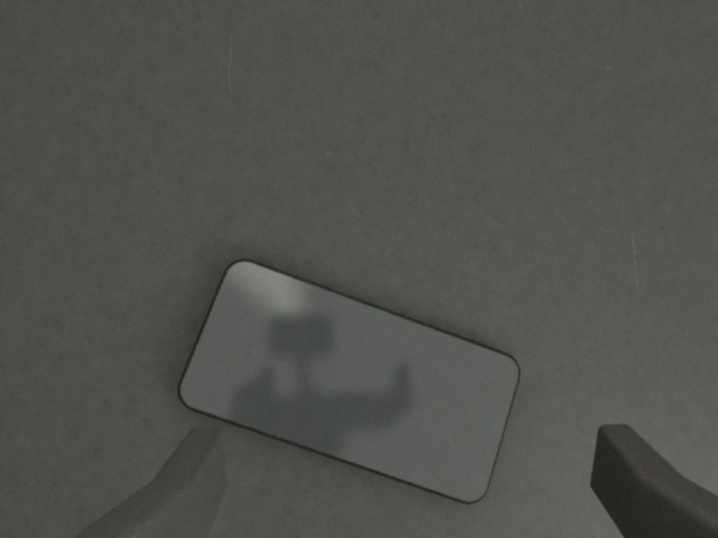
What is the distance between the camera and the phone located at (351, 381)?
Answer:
225 mm, roughly.
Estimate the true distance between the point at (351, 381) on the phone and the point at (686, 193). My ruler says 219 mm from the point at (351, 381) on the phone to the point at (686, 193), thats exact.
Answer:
Straight line: 219 mm.
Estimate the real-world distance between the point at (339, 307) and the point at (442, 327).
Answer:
It comes to 55 mm.
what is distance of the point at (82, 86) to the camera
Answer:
The depth is 238 mm.
